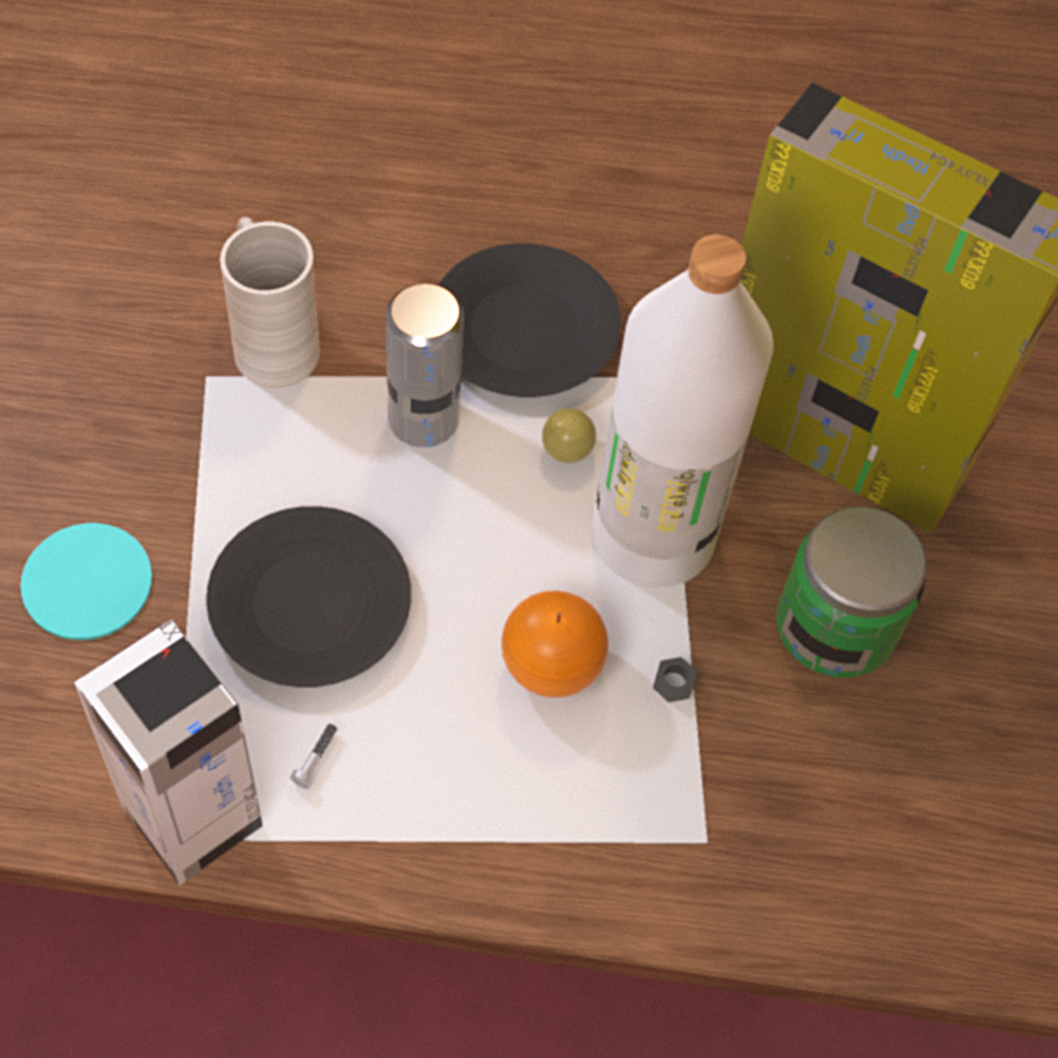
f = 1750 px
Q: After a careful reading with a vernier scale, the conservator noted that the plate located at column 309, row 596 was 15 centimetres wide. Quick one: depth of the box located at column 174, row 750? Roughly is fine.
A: 103 centimetres
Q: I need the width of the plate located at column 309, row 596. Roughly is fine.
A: 15 centimetres
